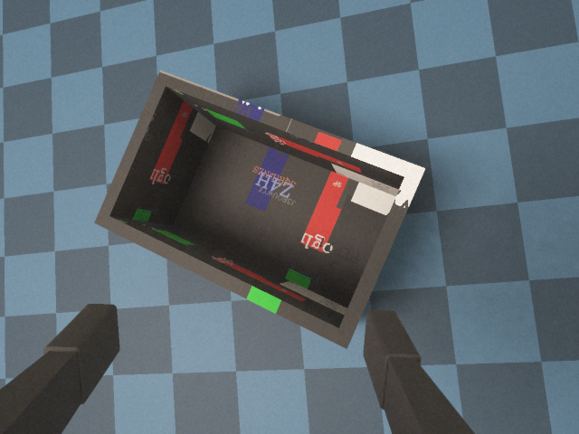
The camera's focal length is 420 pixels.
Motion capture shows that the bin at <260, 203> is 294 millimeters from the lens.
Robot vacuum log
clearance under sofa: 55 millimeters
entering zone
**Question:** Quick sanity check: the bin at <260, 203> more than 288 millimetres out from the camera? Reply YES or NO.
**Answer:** YES

